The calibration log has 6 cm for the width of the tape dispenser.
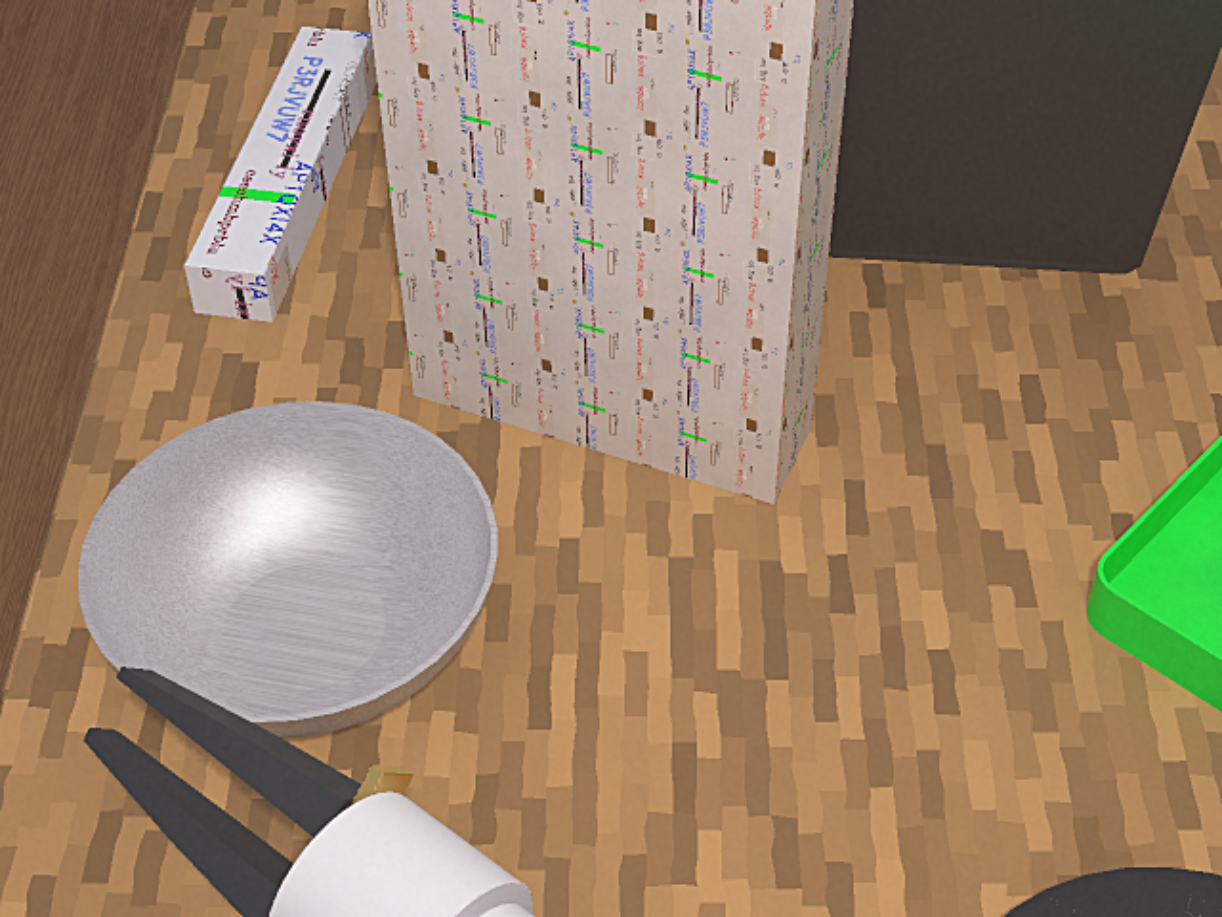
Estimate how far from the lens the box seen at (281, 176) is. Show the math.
True size ≈ 5.2 cm
Endpoints: (239, 153), (327, 191)
Apparent size = sqrt((327 - 239)^2 + (191 - 153)^2) = 96 px
Focal length ≈ 1960 px
Depth = focal length * true size / apparent size = 1960 * 5.2 / 96 = 106.2 cm
